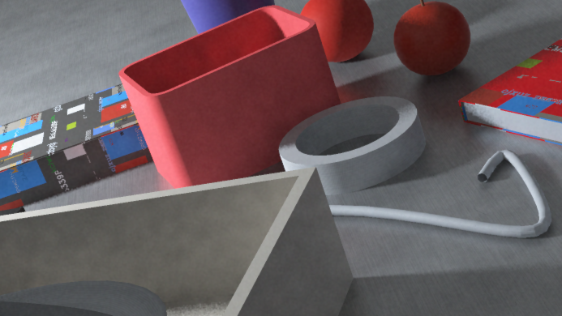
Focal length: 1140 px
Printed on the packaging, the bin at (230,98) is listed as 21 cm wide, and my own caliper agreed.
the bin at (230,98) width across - 21 cm
